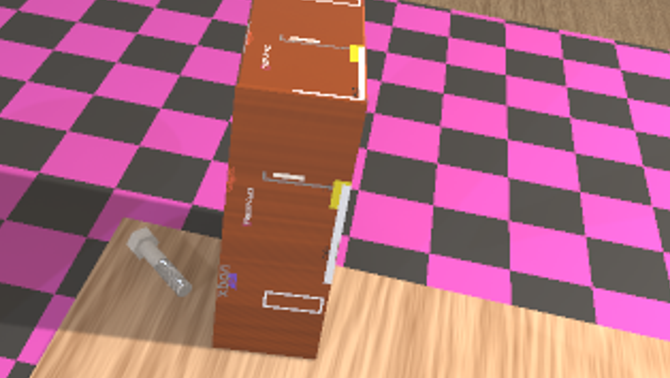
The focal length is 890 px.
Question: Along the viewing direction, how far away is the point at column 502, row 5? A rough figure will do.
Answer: I'd say 103 in.

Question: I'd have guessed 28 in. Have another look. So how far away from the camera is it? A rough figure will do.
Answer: 103 in from the camera.

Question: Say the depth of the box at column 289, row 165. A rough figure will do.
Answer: Estimated at 10 in.

